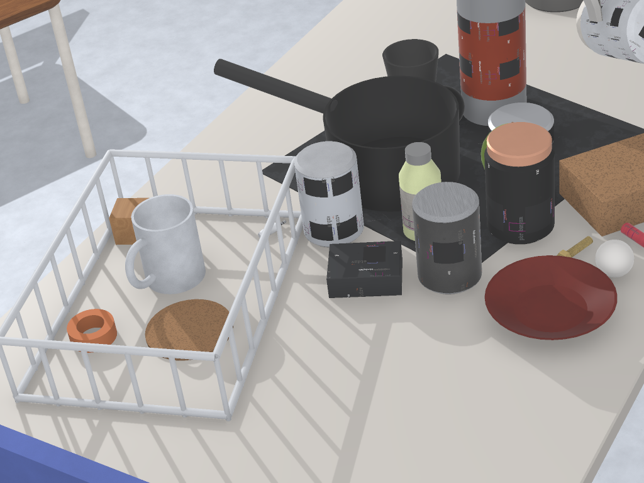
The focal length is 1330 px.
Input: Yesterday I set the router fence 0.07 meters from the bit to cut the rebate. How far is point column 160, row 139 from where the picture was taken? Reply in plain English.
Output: Point column 160, row 139 sits 3.43 meters from the camera.
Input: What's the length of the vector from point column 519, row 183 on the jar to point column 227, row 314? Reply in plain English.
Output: Measured in 3D, the distance from point column 519, row 183 on the jar to point column 227, row 314 is 0.37 meters.
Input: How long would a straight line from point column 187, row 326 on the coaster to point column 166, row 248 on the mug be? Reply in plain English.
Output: The straight-line distance between point column 187, row 326 on the coaster and point column 166, row 248 on the mug is 0.09 meters.
